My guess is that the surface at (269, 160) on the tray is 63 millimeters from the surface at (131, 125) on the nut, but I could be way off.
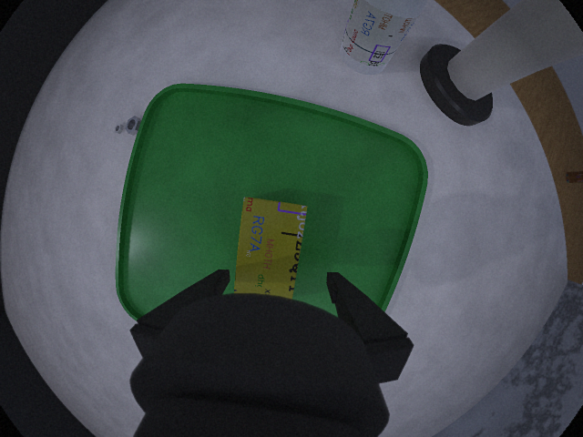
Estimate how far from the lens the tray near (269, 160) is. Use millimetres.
The tray near (269, 160) sits about 159 millimeters away.
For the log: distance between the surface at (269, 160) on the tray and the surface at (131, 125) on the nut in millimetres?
The distance is about 151 millimeters.
